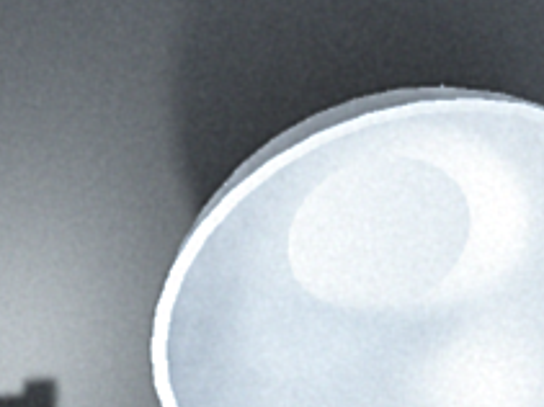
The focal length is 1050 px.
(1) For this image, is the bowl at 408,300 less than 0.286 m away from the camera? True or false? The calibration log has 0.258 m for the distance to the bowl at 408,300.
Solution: True.
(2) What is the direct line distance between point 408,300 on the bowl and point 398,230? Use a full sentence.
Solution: The distance from point 408,300 on the bowl to point 398,230 is 0.022 m.
